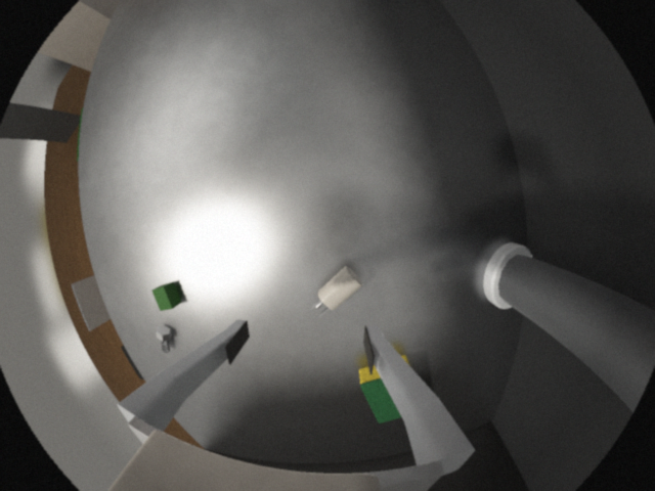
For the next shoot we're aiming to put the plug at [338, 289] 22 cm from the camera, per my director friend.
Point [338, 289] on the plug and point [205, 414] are 44.2 cm apart.
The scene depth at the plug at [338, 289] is 21.7 cm.
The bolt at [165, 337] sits 25.6 cm from the camera.
